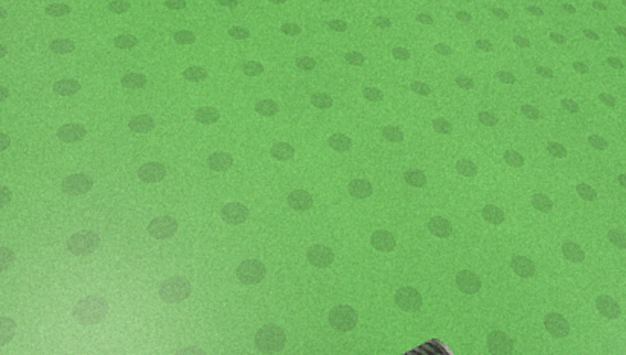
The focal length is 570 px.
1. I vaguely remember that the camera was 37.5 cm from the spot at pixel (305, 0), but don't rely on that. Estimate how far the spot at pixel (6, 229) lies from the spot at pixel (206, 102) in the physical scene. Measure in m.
~0.084 metres
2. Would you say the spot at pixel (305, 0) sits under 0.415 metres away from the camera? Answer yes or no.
yes
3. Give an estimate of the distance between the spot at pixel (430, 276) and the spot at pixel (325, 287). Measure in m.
~0.038 metres
